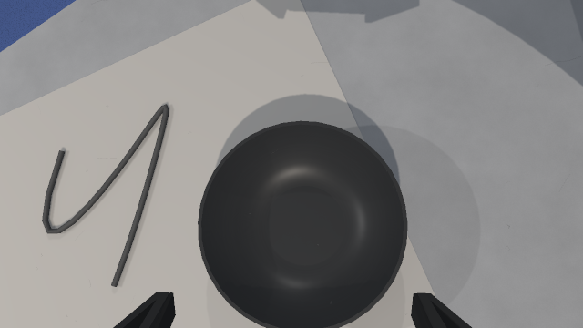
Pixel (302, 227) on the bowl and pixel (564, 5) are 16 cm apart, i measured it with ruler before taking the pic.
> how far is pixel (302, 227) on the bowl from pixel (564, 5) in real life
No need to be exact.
16 cm
